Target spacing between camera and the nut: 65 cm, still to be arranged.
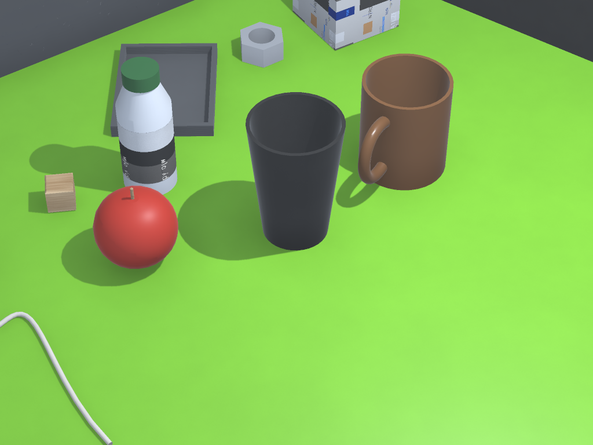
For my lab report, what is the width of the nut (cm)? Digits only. 3.8
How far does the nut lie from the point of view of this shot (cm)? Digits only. 125.3
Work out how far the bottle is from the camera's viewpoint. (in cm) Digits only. 108.1
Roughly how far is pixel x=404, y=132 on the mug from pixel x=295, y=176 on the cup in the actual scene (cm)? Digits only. 12.2
